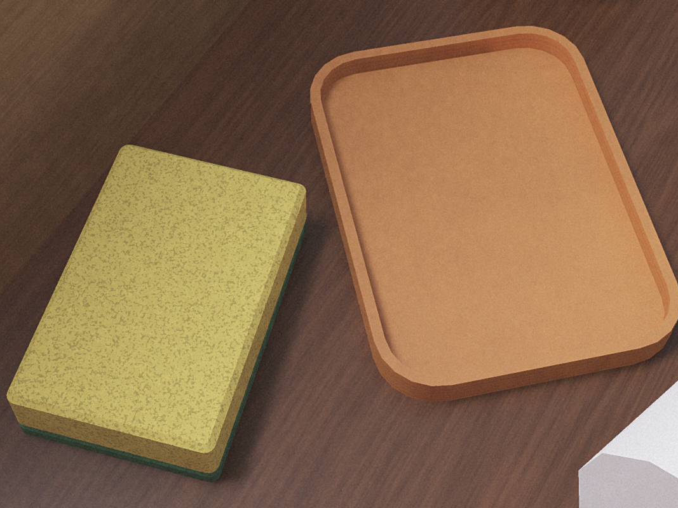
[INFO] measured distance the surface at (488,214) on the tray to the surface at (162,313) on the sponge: 12.2 centimeters
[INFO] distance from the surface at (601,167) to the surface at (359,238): 9.3 centimeters
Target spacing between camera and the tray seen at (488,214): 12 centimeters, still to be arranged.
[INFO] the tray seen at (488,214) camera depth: 45.1 centimeters
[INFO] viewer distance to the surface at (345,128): 47 centimeters
